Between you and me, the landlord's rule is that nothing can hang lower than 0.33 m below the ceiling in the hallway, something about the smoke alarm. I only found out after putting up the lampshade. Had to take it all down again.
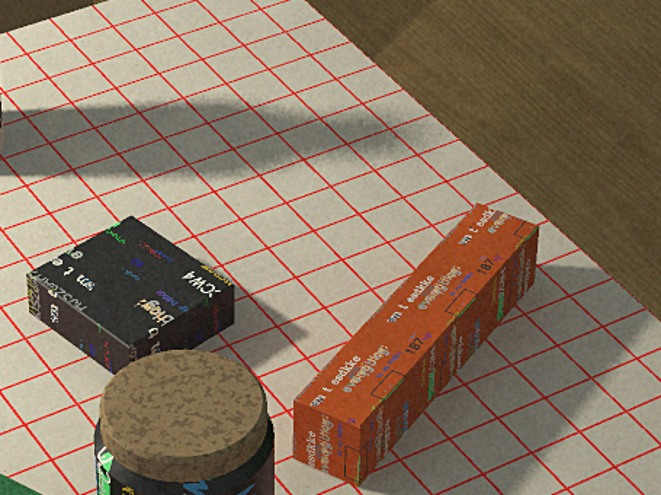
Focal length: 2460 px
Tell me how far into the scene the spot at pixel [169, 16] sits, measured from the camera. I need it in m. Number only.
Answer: 1.52
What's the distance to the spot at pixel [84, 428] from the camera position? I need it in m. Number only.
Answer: 1.23
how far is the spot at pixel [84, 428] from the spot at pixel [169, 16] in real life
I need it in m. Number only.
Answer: 0.37
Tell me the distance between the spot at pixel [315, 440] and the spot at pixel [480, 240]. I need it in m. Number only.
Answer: 0.16
